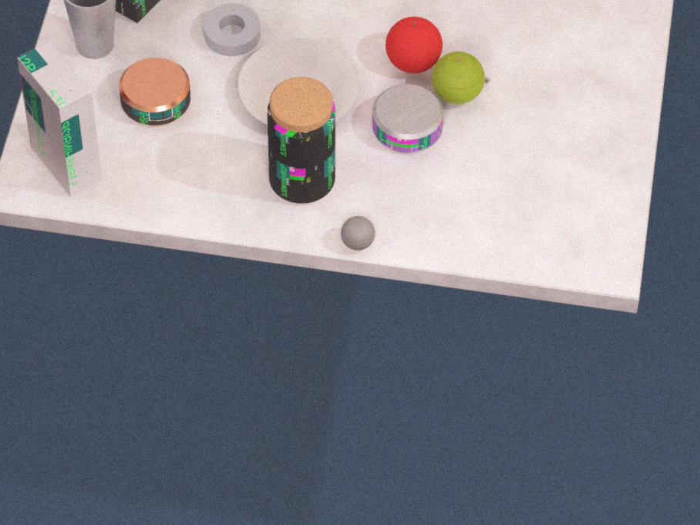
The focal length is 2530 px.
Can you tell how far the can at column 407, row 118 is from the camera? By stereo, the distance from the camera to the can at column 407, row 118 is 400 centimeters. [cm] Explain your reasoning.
Depth = 400.0 cm, as given
So the depth is 400.0 cm.
